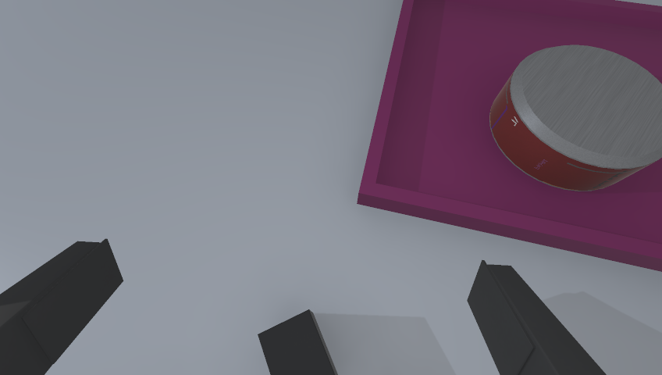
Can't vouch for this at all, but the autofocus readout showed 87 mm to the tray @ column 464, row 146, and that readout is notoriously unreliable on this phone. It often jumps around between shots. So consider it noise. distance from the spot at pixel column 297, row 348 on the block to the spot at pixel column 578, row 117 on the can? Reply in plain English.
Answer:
My estimate is 178 mm.
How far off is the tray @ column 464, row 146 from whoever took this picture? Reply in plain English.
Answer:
Roughly 193 mm.
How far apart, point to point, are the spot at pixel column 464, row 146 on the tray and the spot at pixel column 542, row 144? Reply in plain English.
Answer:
Estimated: 43 mm.
